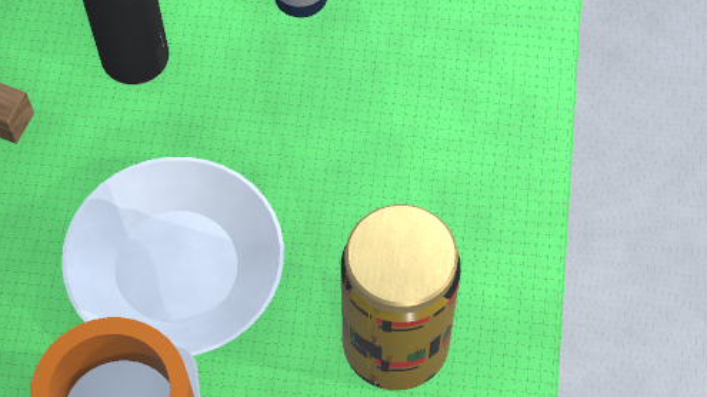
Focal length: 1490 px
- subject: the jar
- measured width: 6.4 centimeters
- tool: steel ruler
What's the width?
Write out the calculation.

Actual size = 6.4 cm (as stated)
So the width is 6.4 cm.
